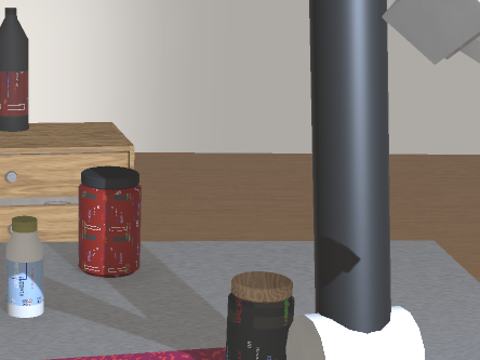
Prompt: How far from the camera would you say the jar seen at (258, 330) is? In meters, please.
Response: about 1.33 m

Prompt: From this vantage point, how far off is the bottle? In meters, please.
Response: about 1.53 m

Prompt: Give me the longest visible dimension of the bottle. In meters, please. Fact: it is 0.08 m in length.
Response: 0.08 m

